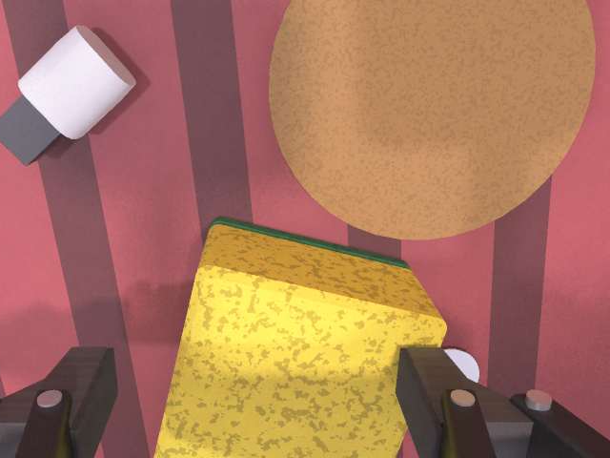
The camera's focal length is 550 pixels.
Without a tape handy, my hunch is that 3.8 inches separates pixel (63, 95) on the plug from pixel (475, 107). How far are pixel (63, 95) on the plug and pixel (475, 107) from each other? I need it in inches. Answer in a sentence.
The direct distance between pixel (63, 95) on the plug and pixel (475, 107) works out to 4.2 inches.
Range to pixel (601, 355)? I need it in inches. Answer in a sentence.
Pixel (601, 355) sits 7.3 inches from the camera.
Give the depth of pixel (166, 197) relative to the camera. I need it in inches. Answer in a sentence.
Seen from the camera, pixel (166, 197) lies at a depth of 6.2 inches.
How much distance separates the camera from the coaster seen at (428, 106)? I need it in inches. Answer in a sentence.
Seen from the camera, the coaster seen at (428, 106) lies at a depth of 6 inches.
